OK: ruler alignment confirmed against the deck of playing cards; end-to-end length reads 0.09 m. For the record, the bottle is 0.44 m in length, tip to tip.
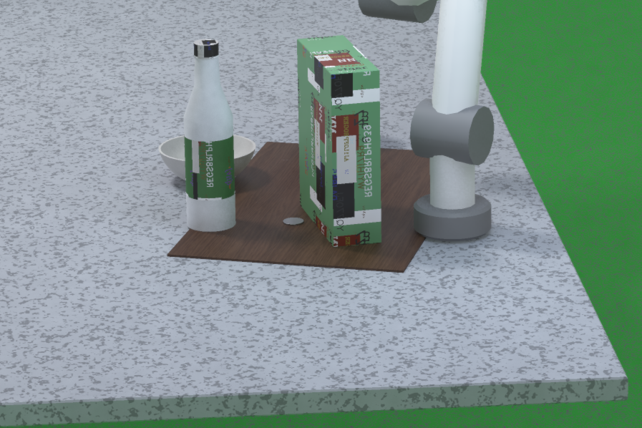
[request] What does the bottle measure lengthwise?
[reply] 0.44 m
